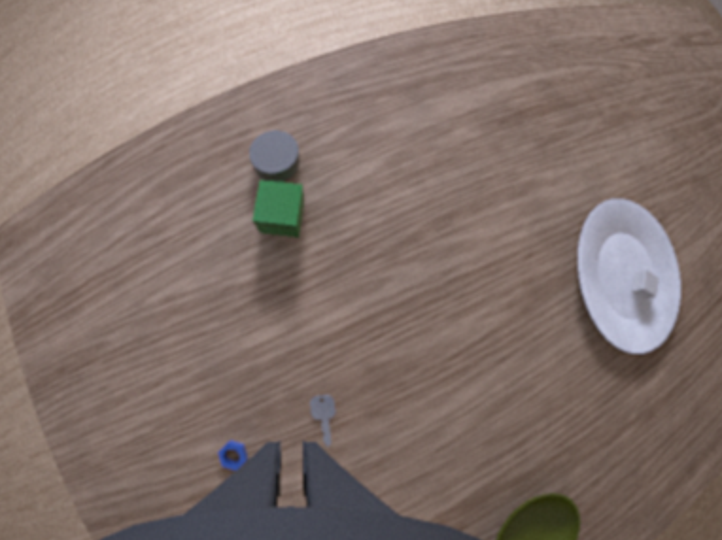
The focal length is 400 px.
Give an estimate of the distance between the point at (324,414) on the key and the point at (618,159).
51 cm.
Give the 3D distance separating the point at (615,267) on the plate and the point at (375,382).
33 cm.
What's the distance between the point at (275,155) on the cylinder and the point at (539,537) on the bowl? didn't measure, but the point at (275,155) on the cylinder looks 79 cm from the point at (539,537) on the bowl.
52 cm.
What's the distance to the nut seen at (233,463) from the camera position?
34 cm.
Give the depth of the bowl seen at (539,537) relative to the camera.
36 cm.
